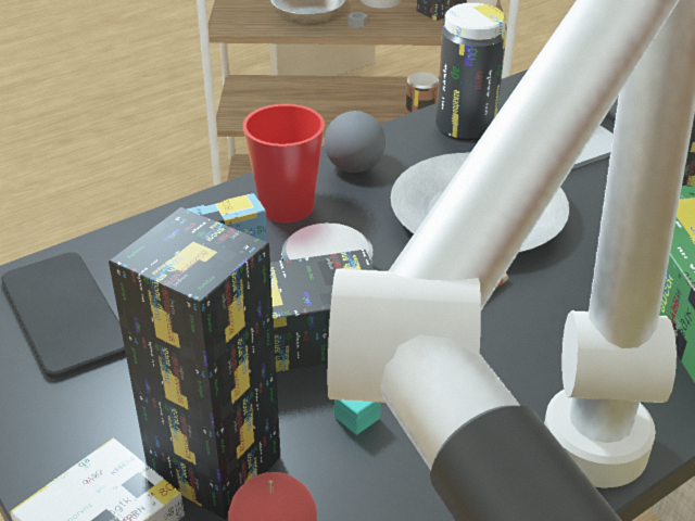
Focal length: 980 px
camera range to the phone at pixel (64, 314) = 87.5 cm
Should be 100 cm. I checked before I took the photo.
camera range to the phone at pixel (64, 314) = 100 cm
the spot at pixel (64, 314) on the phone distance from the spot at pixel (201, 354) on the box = 35.5 cm
